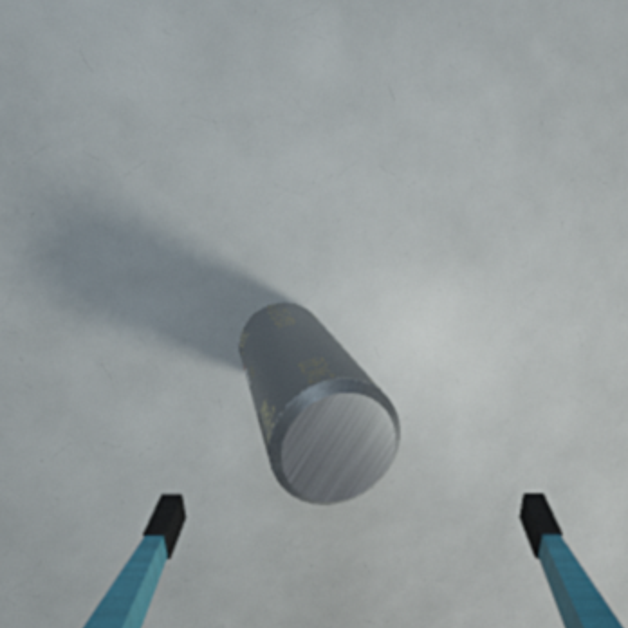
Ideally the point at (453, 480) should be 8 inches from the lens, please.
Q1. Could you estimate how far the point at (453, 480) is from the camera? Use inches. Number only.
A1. 15

